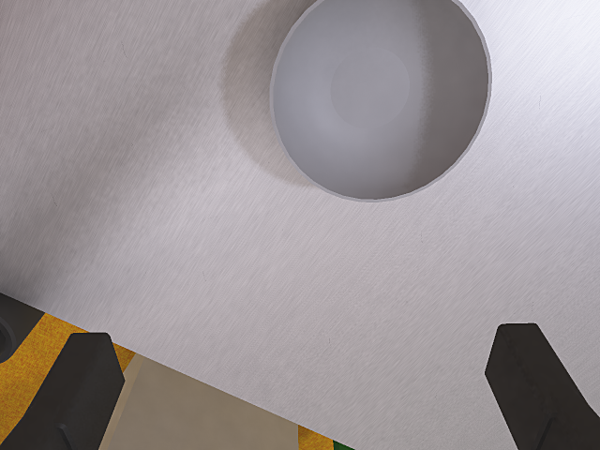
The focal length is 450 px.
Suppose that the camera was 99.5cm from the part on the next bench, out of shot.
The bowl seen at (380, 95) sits 41.3cm from the camera.
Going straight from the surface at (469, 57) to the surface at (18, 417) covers 214.3cm.
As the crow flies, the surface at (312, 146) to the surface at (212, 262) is 17.5cm.
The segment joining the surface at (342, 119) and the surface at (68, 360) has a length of 36.9cm.
